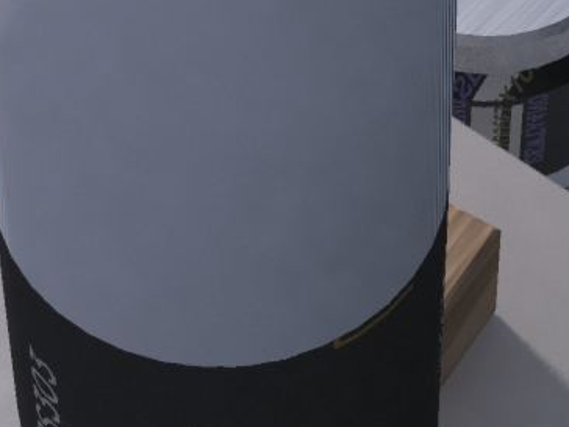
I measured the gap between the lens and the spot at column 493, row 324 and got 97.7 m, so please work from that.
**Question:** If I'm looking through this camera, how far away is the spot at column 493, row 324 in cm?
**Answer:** Roughly 97.7 cm. The 97.7 m figure must have the wrong number or unit.

